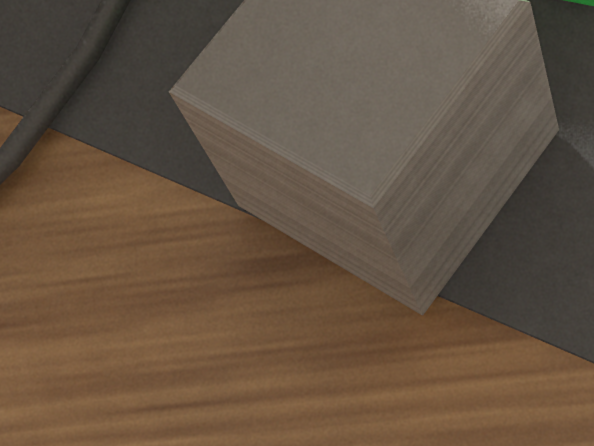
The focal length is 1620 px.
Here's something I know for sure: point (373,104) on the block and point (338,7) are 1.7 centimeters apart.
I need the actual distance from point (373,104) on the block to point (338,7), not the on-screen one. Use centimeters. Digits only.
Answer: 1.7
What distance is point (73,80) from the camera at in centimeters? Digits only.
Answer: 26.9
